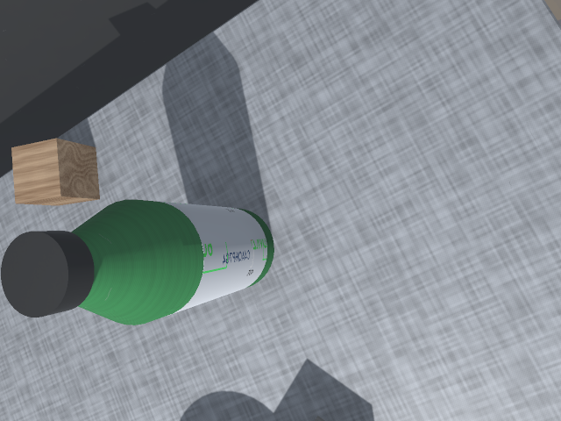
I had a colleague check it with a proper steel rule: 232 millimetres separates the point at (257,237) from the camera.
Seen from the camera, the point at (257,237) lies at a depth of 232 millimetres.
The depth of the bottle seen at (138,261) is 146 millimetres.
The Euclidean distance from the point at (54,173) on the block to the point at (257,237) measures 124 millimetres.
